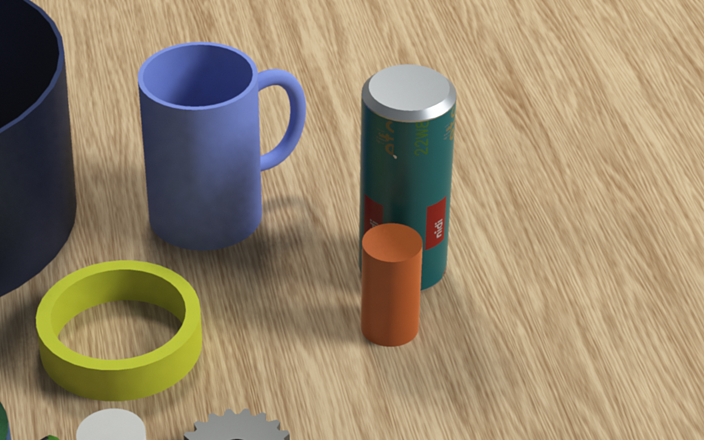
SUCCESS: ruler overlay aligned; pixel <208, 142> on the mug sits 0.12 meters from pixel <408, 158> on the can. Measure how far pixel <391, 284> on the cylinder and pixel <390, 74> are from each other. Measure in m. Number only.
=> 0.113
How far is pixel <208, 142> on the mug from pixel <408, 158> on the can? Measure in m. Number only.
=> 0.12
